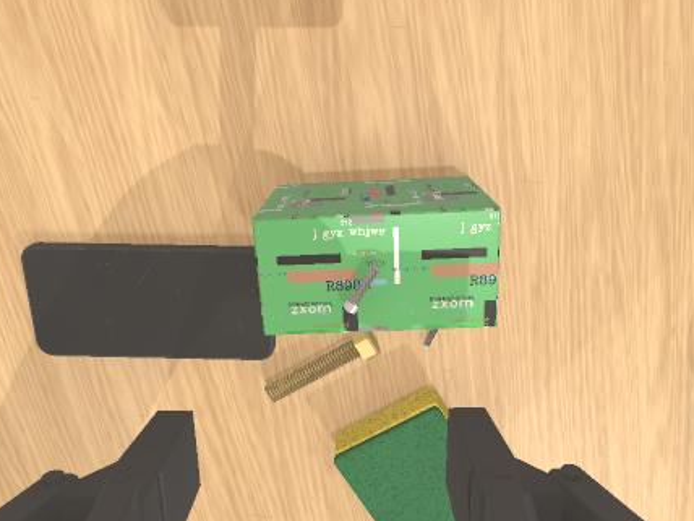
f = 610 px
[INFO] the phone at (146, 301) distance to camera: 13.8 inches
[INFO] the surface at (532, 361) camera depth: 14.3 inches
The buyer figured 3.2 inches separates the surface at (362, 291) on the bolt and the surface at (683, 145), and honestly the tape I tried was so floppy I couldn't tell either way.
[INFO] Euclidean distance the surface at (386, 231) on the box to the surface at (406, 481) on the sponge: 6.9 inches
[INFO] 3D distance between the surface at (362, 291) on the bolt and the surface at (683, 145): 7.8 inches
